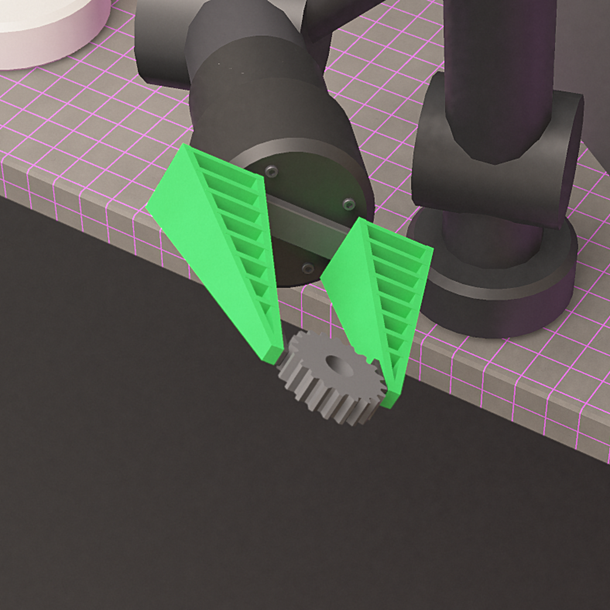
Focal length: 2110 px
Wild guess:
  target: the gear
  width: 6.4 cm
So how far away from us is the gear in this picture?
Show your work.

Real span ≈ 3.6 cm
Endpoints: (288, 349), (377, 408)
Span in the image = sqrt((377 - 288)^2 + (408 - 349)^2) = 107 px
Distance = focal length * real span / span in the image = 2110 * 3.6 / 107 = 71.0 cm
